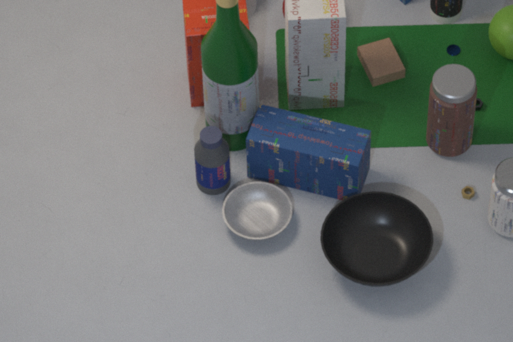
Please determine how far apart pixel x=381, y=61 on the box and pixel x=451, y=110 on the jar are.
My estimate is 20 cm.
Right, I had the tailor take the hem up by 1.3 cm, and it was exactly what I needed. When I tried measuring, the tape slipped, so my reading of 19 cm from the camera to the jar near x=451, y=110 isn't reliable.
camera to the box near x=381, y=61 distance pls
315 cm, roughly.
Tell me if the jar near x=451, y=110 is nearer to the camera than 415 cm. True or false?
true
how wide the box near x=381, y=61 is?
5 cm or so.
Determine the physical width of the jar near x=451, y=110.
Around 6 cm, I'd say.
